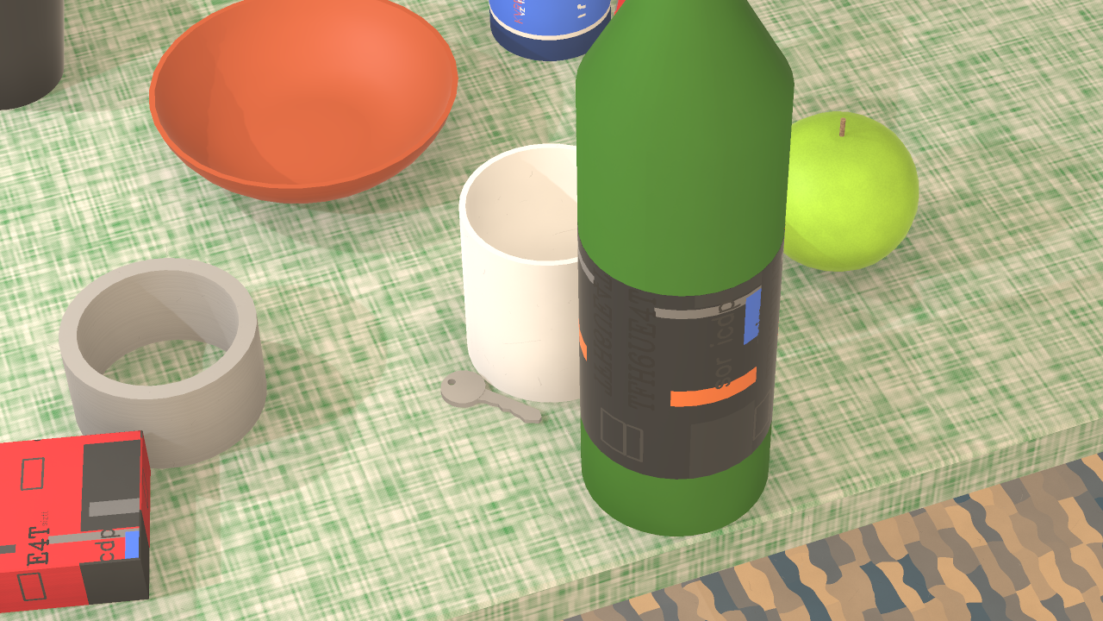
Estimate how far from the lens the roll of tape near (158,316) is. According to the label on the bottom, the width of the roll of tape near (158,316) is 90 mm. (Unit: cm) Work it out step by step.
Actual span ~ 9.0 cm (your figure)
Edge pixels: (68, 383), (260, 342)
Apparent span = sqrt((260 - 68)**2 + (383 - 342)**2) = 196 px
Focal length ~ 2480 px
Distance = focal length * actual span / apparent span = 2480 * 9.0 / 196 = 113.9 cm
